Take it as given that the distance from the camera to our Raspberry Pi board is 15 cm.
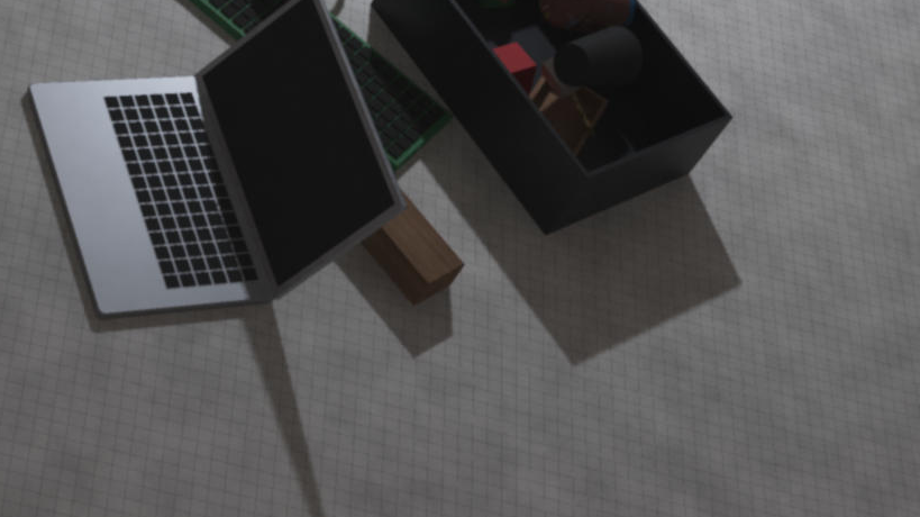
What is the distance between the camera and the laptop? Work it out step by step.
Physical span: about 35.5 cm
Endpoints: (66, 223), (370, 115)
Apparent span = sqrt((370 - 66)^2 + (223 - 115)^2) = 323 px
Focal length: about 2290 px
Distance from the camera = focal length * physical span / apparent span = 2290 * 35.5 / 323 = 251.7 cm
